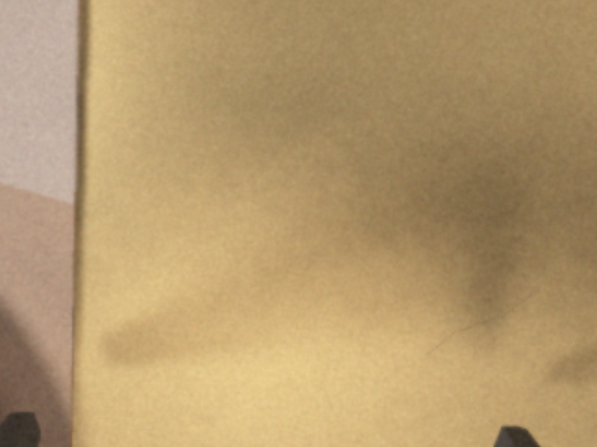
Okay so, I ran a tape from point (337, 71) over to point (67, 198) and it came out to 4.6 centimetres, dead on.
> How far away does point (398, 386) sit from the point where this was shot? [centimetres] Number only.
11.5
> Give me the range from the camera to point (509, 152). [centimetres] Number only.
8.9
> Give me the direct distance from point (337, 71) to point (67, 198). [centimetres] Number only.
4.6
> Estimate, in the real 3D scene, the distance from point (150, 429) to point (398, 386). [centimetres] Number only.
5.5
